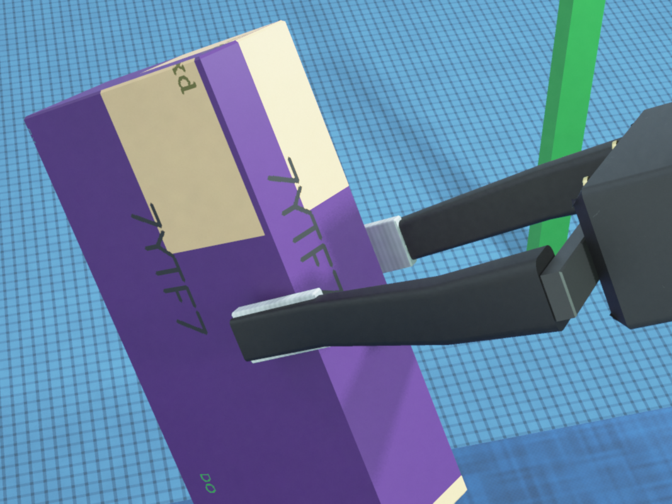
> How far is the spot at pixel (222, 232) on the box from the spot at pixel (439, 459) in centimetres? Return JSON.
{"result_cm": 10.6}
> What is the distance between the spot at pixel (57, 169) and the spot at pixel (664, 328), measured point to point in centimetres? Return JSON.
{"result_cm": 152}
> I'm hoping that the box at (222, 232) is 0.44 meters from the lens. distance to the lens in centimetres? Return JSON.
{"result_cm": 40.3}
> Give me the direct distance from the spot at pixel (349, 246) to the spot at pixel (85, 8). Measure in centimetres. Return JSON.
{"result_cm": 211.6}
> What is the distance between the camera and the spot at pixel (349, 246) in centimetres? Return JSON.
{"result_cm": 41.5}
